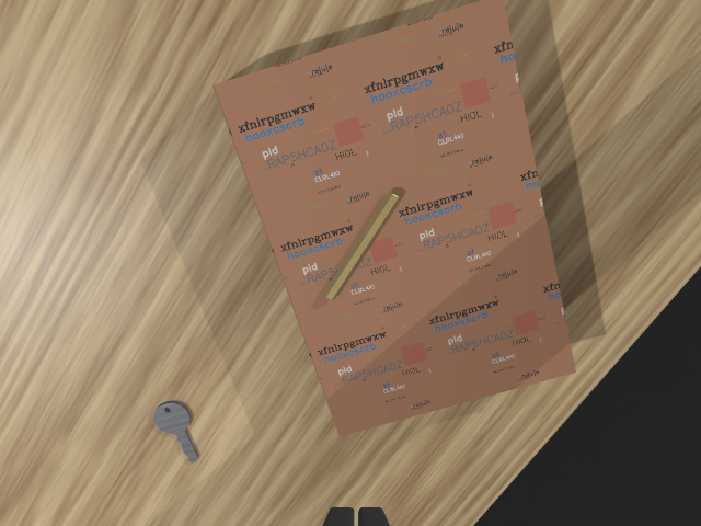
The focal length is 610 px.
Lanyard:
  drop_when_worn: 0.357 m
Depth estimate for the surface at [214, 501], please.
About 0.43 m from the camera.
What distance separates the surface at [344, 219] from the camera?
It's about 0.329 m away.
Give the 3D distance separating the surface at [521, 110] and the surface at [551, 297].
I get 0.108 m.
